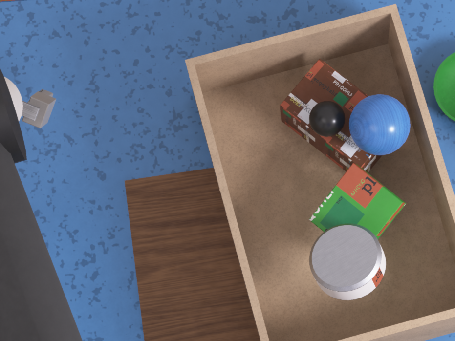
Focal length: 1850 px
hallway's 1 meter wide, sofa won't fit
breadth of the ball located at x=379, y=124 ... 0.07 meters
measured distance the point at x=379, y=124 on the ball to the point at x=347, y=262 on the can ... 0.16 meters
